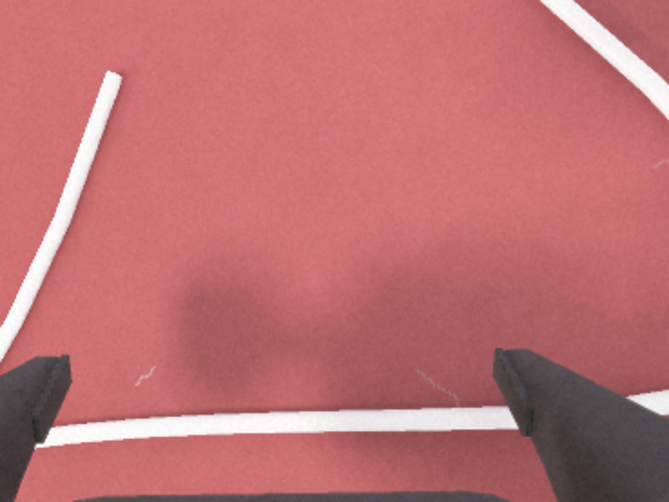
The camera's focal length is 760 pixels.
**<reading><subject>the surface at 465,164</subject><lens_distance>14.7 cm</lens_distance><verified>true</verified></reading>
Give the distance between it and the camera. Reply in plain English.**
The camera sees the surface at 465,164 at a depth of 14.7 cm.

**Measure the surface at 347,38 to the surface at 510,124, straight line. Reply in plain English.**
The segment joining the surface at 347,38 and the surface at 510,124 has a length of 3.8 cm.

